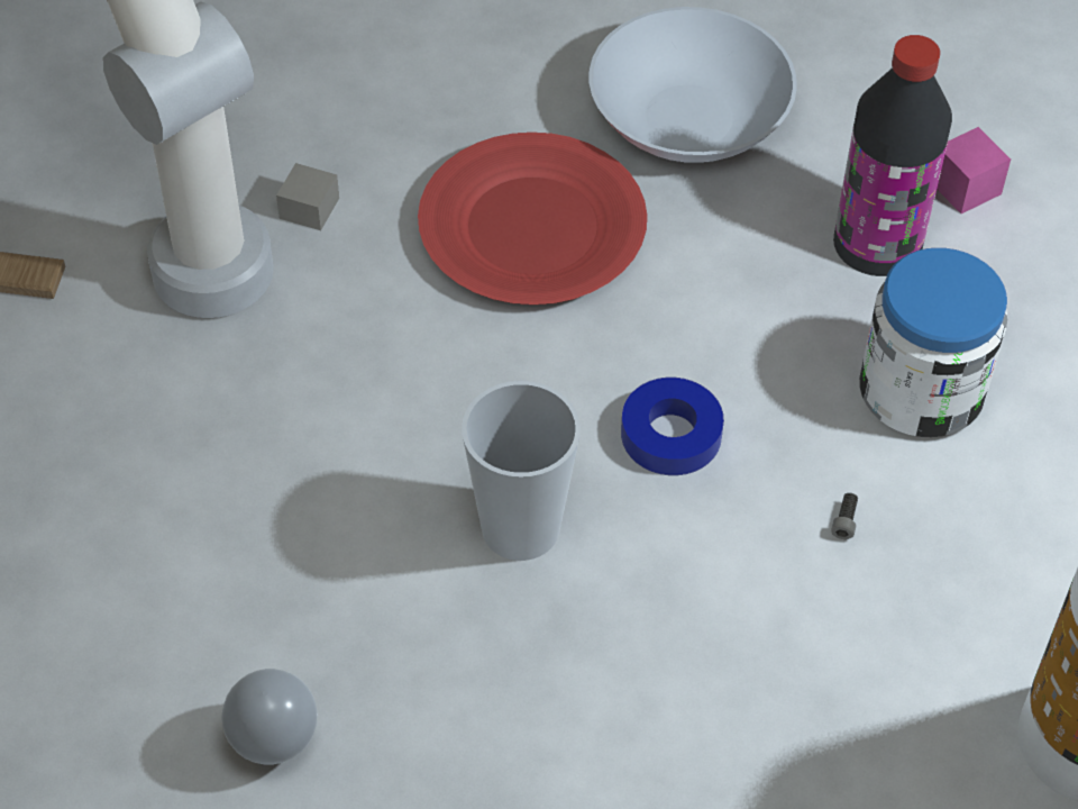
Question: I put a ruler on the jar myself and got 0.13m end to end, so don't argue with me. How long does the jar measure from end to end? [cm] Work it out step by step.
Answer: True size = 13.0 cm (as stated)
There's nothing to calculate: the length is 13.0 cm.
